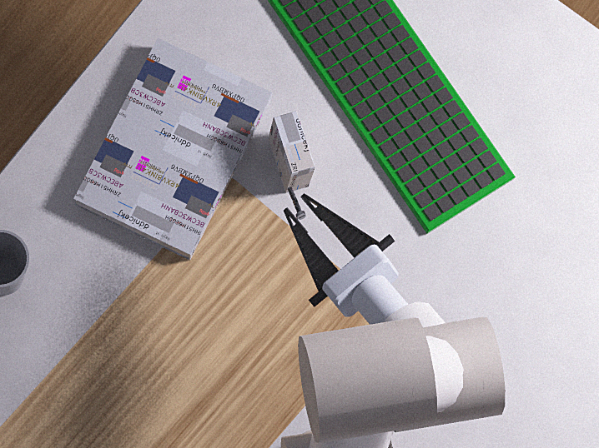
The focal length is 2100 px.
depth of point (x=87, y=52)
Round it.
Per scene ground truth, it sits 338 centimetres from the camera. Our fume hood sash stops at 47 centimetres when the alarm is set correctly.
Relative to the camera, point (x=87, y=52) sits at a depth of 338 centimetres.
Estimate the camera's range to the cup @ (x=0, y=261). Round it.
The z-distance from the camera to the cup @ (x=0, y=261) is 249 centimetres.
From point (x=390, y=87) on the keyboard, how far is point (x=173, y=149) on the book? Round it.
Point (x=390, y=87) on the keyboard and point (x=173, y=149) on the book are 28 centimetres apart.
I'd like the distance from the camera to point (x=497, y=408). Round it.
The z-distance from the camera to point (x=497, y=408) is 218 centimetres.
